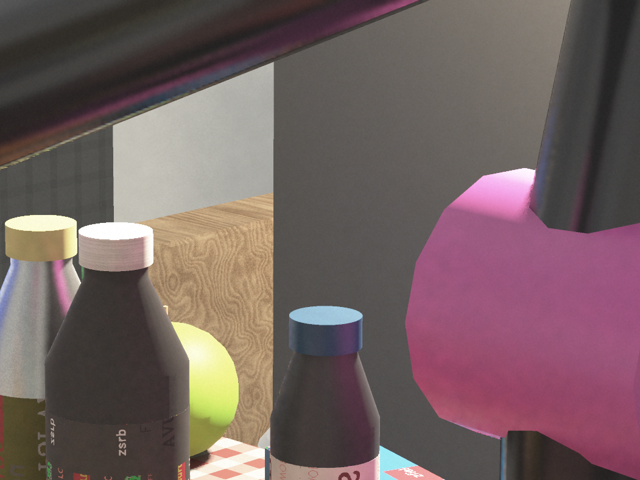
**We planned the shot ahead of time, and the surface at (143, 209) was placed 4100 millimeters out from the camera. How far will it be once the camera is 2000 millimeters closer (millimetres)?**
2100

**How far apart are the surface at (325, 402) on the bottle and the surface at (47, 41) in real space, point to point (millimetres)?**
274

